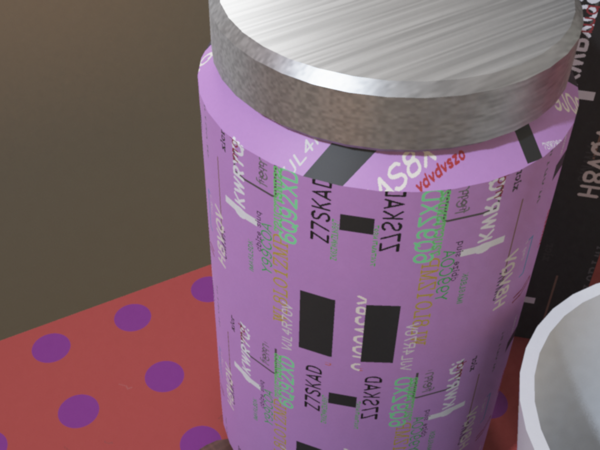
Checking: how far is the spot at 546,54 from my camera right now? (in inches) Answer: 6.1 inches
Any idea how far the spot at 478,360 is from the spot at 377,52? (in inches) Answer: 3.2 inches
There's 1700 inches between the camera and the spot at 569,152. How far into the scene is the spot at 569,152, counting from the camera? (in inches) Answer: 1700 inches can't be right. It looks like about 9.4 inches.
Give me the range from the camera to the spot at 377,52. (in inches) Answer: 6 inches
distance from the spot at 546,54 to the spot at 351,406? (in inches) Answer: 3.6 inches
